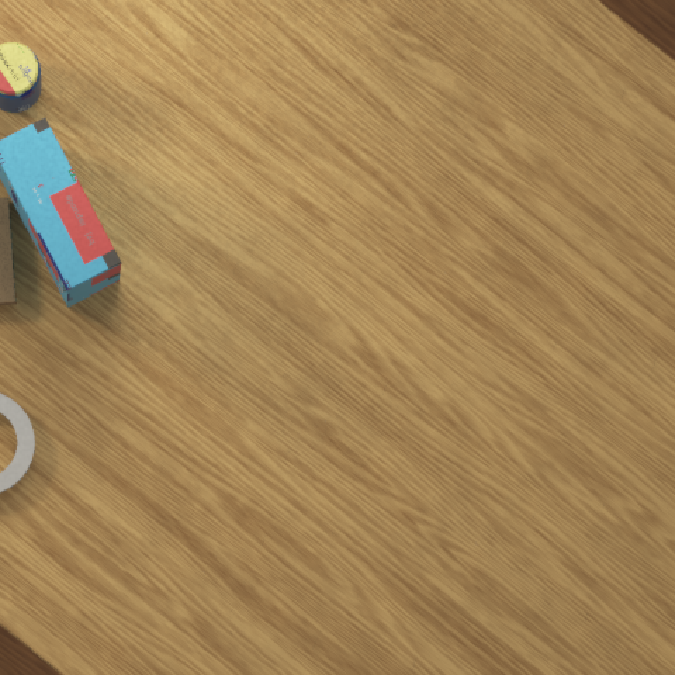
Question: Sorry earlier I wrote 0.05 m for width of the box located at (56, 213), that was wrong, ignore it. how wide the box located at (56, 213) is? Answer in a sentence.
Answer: The box located at (56, 213) has a width of 0.07 m.

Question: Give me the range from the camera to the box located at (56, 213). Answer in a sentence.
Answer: Measured from the camera, the box located at (56, 213) is 3.13 m away.

